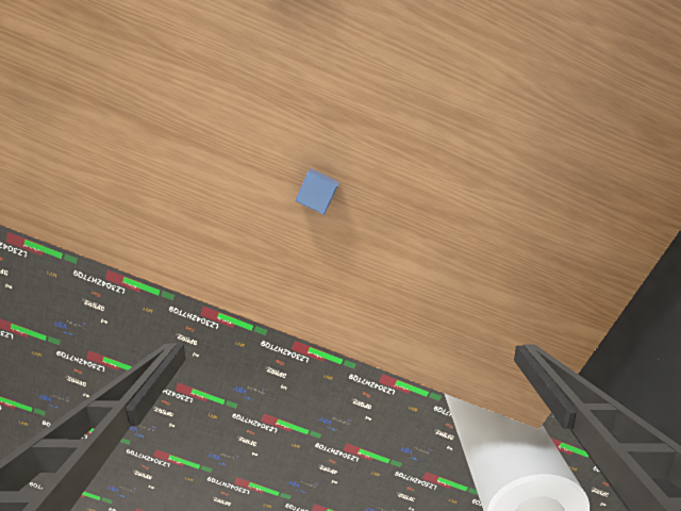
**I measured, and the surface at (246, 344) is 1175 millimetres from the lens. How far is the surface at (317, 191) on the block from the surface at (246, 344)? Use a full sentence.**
From the surface at (317, 191) on the block to the surface at (246, 344) it is 1010 millimetres.

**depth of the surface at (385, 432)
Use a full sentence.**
Relative to the camera, the surface at (385, 432) sits at a depth of 1256 millimetres.

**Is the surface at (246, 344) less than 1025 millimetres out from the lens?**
no

